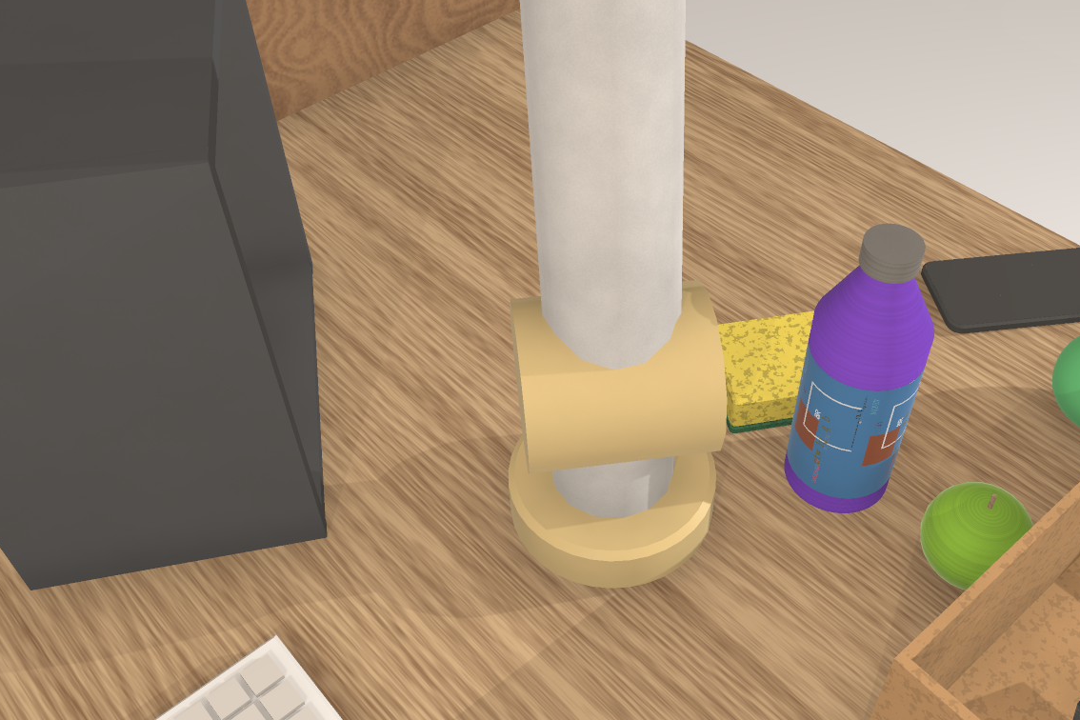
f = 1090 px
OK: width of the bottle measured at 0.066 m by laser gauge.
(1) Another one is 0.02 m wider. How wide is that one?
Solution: 0.086 m
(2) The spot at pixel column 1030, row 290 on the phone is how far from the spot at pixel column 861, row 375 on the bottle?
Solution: approx. 0.3 m
